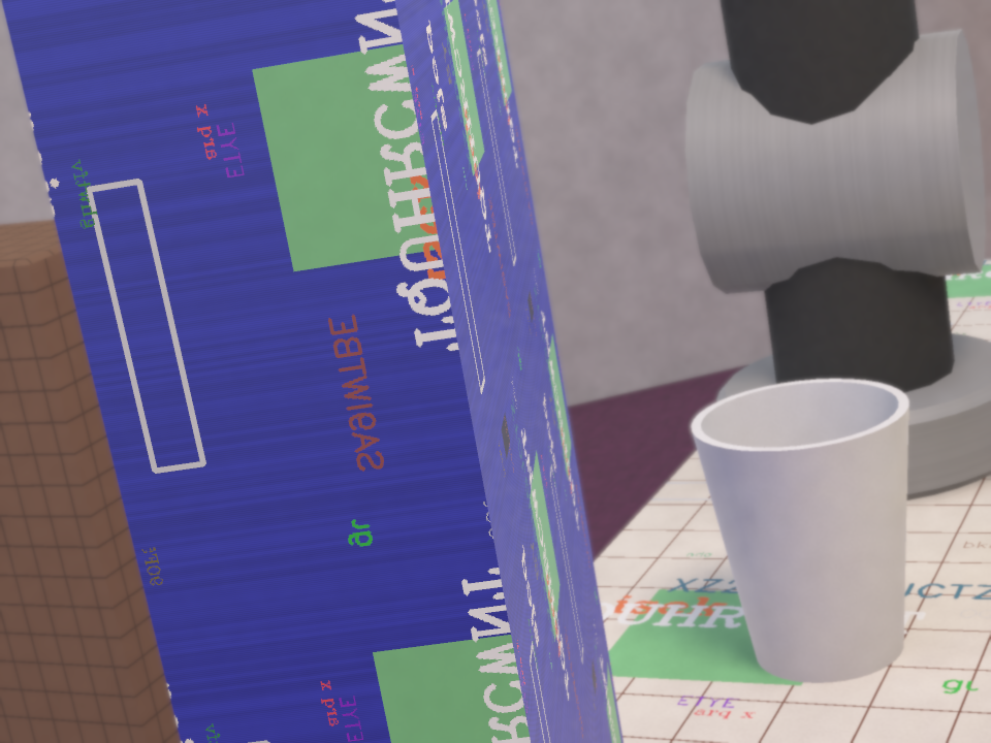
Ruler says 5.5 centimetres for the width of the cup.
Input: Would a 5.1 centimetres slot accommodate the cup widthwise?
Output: no
